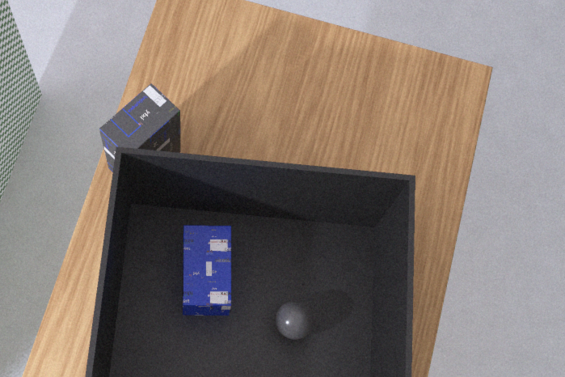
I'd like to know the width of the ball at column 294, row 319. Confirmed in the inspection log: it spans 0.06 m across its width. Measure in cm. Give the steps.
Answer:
True span = 6.0 cm (your figure)
So the width is 6.0 cm.
